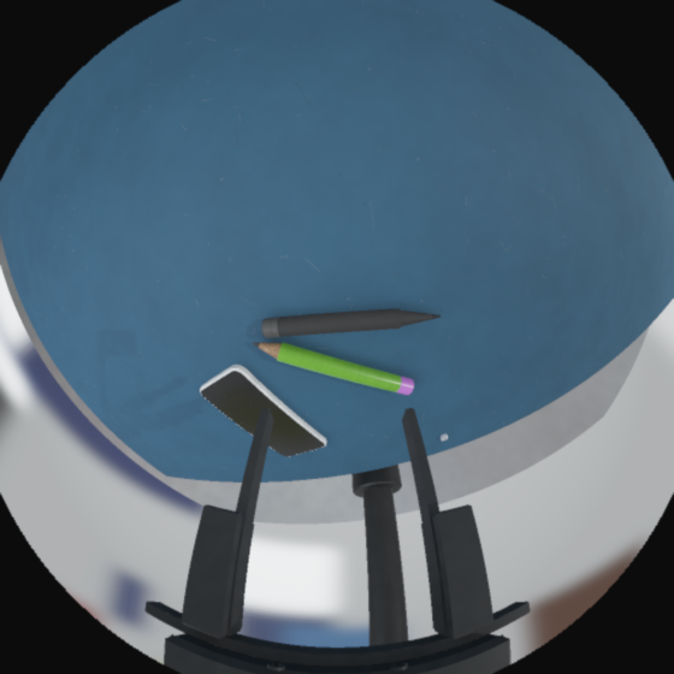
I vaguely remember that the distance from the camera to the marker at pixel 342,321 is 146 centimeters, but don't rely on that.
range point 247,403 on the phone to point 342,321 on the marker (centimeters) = 14
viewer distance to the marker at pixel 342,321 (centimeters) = 17
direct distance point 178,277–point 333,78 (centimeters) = 19
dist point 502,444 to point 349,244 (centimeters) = 290
